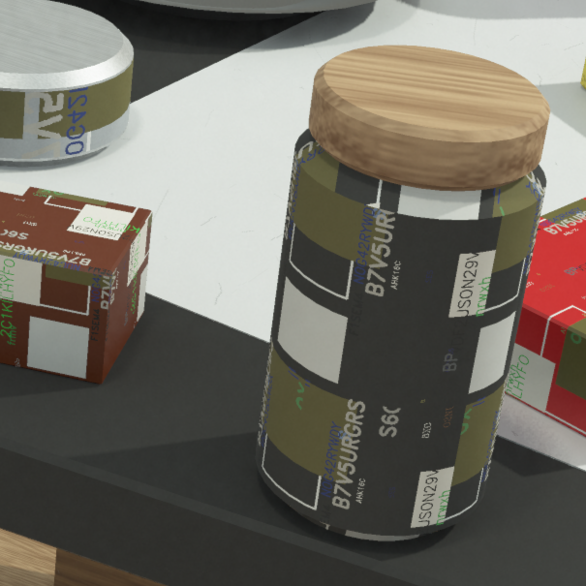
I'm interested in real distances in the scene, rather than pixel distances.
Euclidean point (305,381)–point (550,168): 26 cm
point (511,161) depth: 40 cm
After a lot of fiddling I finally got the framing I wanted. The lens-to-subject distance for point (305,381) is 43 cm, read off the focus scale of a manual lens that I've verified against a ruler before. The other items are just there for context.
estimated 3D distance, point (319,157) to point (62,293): 10 cm
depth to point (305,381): 43 cm
